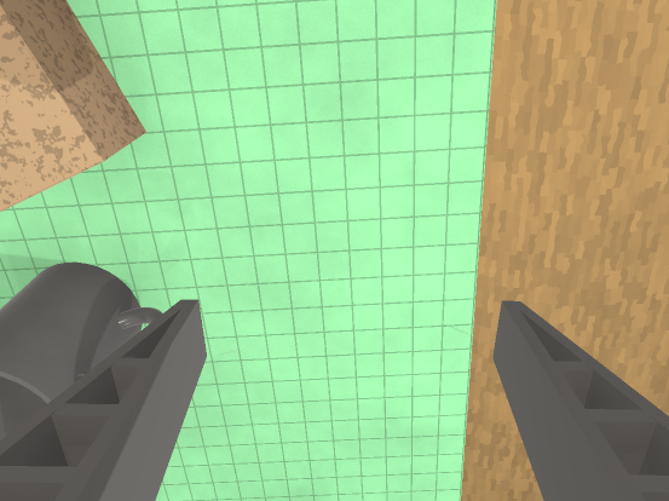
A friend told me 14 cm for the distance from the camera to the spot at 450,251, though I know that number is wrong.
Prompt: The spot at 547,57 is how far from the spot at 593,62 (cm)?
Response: Around 7.6 cm

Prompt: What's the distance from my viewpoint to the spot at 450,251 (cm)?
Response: Around 32.3 cm

